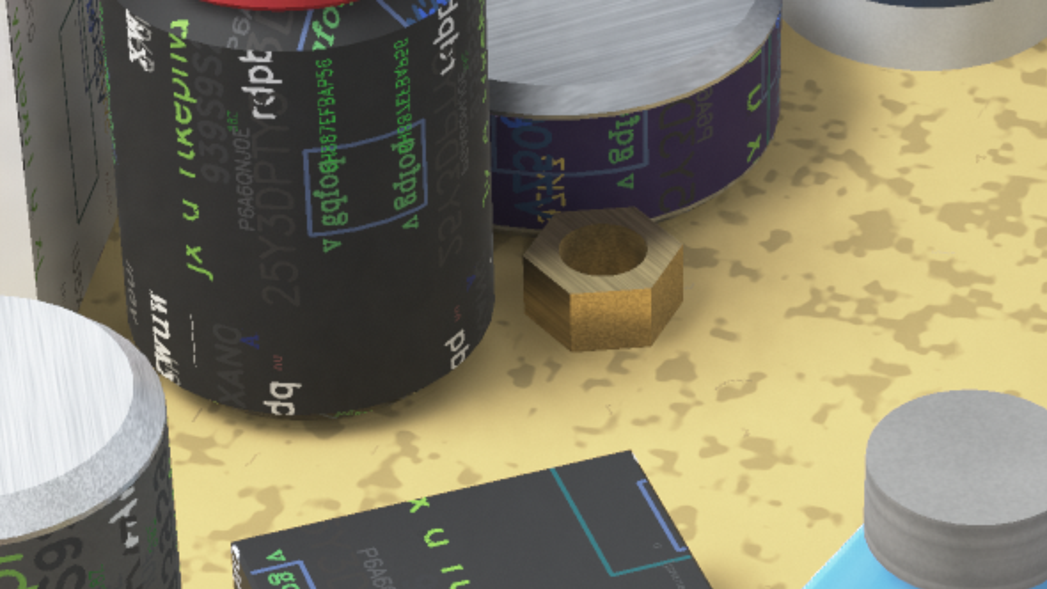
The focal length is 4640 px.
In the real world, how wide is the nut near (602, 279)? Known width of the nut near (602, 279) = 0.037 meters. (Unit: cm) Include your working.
Actual size = 3.7 cm (as stated)
So the width is 3.7 cm.
